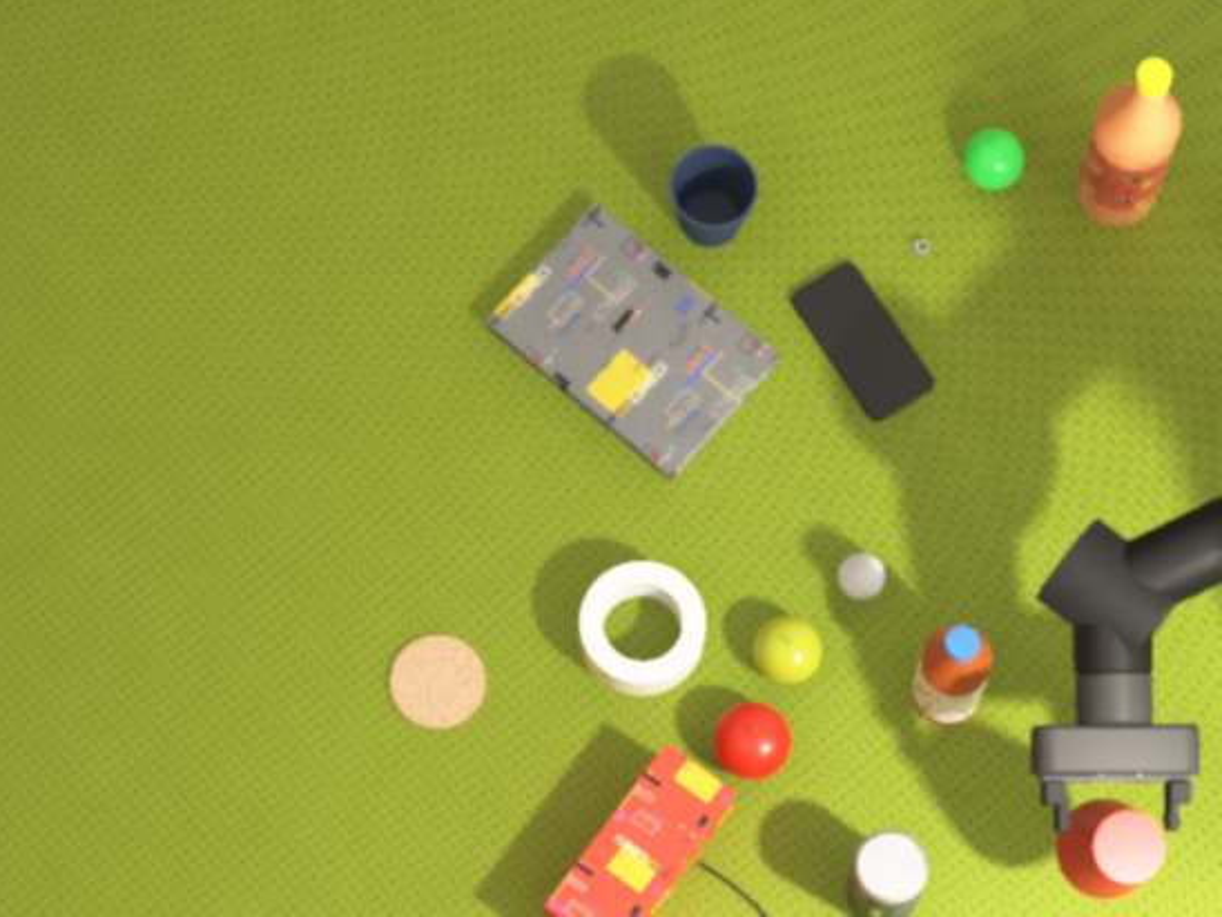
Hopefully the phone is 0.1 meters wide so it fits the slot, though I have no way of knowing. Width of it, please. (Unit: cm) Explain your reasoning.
Distance from the camera: about 473.5 cm
Edges: (833, 362), (893, 320)
Apparent span = sqrt((893 - 833)^2 + (362 - 320)^2) = 73 px
Focal length: about 5020 px
Physical span = distance from the camera * apparent span / focal length = 473.5 * 73 / 5020 = 6.9 cm
